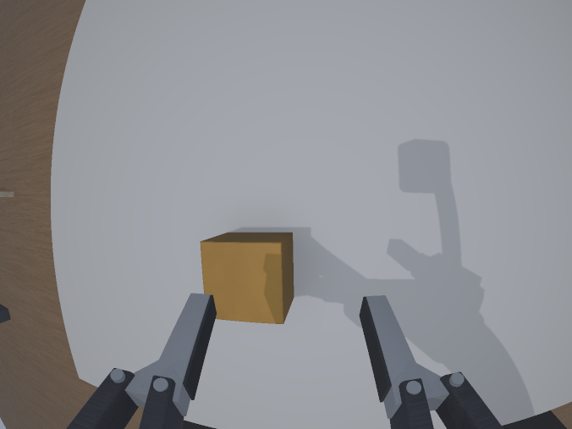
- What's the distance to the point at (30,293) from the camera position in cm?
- The camera is 132.7 centimetres from the point at (30,293).
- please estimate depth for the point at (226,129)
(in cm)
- I'd estimate 22 centimetres.
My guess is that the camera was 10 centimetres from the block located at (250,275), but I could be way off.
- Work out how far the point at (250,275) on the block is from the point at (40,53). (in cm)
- Around 232.5 centimetres, point to point.
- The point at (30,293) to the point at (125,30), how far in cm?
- It comes to 203.8 centimetres.
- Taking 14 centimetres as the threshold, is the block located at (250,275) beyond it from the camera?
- Yes
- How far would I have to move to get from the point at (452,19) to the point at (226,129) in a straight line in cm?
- 22.8 centimetres or so.
